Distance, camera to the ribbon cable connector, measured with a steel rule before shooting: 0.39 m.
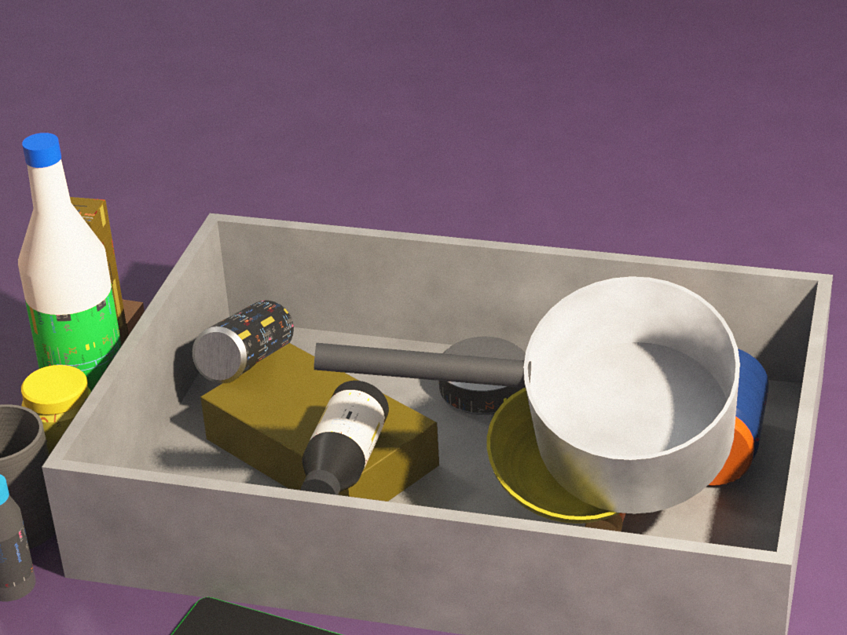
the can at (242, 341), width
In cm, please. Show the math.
Distance from the camera: about 172.0 cm
Edges: (228, 317), (256, 363)
Apparent span = sqrt((256 - 228)^2 + (363 - 317)^2) = 54 px
Focal length: about 1880 px
Physical span = distance from the camera * apparent span / focal length = 172.0 * 54 / 1880 = 4.9 cm
